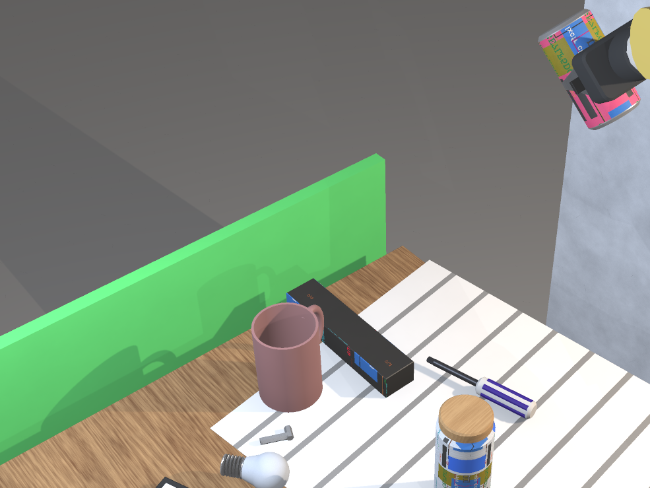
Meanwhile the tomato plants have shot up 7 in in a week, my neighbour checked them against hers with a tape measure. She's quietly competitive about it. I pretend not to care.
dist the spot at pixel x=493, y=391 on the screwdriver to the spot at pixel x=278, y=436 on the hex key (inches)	10
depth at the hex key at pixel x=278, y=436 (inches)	51
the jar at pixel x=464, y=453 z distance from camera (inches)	44
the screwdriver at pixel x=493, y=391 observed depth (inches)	52
